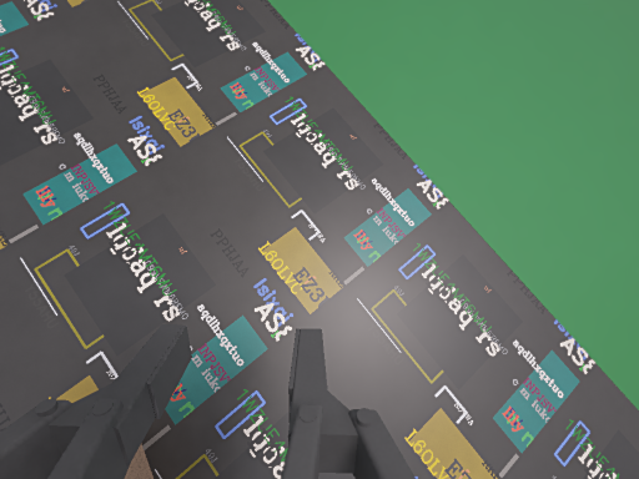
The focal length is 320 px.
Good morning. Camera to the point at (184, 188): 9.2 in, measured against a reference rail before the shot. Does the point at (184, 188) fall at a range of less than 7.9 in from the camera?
No
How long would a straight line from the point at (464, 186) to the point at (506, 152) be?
Around 7 in
